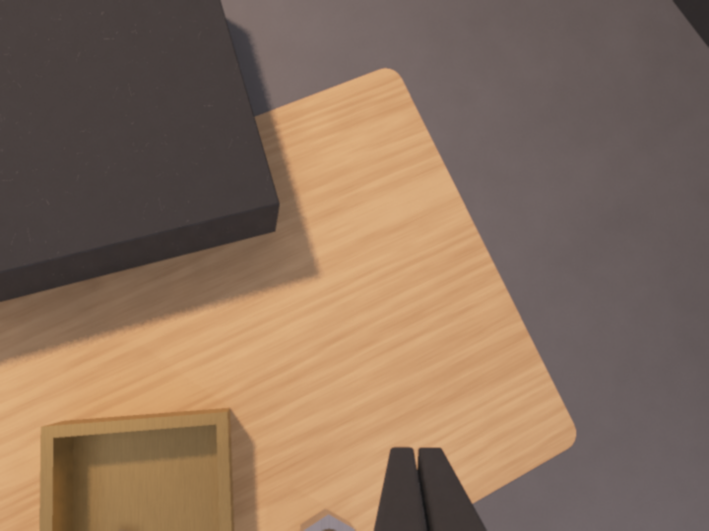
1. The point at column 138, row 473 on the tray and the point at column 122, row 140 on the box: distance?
200 mm.
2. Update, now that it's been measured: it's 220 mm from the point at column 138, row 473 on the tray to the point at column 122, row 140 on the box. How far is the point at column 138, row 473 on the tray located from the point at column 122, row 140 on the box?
220 mm.
